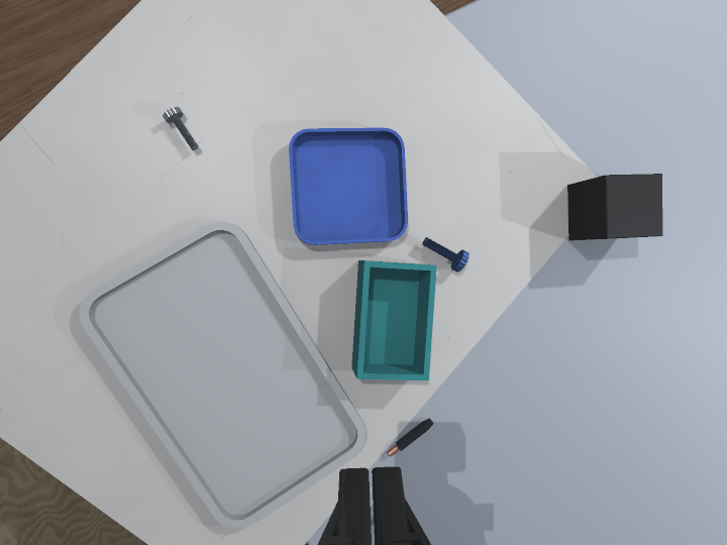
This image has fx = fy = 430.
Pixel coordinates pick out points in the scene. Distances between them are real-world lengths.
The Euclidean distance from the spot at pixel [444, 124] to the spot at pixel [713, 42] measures 28 cm.
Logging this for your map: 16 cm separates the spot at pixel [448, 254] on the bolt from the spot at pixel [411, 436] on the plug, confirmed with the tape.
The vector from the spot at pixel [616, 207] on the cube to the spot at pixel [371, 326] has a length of 22 cm.
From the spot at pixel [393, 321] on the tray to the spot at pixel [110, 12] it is 95 cm.
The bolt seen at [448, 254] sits 37 cm from the camera.
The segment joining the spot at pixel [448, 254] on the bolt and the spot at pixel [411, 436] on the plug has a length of 16 cm.
